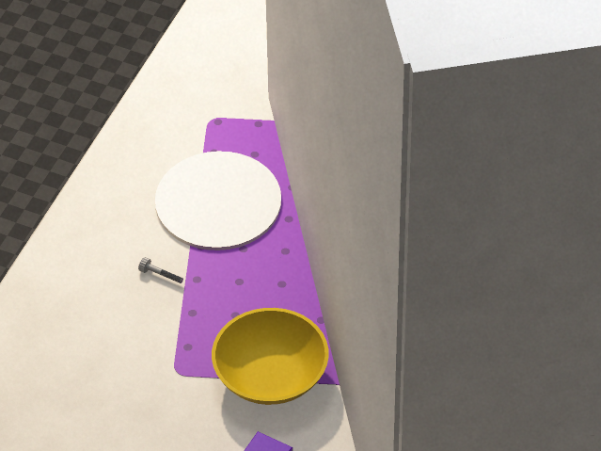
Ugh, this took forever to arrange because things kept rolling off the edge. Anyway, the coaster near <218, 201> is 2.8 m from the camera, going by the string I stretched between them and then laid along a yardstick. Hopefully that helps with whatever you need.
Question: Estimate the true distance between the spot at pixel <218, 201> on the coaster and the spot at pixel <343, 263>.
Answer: Approx. 0.34 m.

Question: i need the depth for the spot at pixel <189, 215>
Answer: Approx. 2.79 m.

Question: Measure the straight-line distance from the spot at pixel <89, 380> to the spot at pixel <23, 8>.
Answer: Approx. 1.52 m.

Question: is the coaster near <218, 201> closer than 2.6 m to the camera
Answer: Nope.

